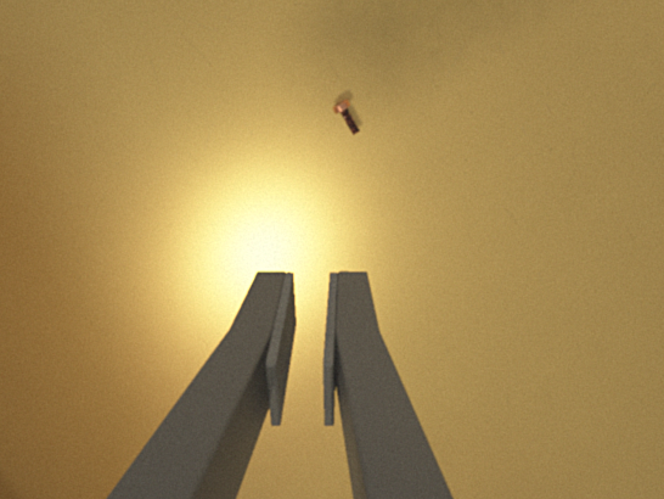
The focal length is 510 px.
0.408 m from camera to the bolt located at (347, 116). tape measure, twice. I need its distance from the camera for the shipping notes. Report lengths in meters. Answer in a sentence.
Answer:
That's 0.408 m.
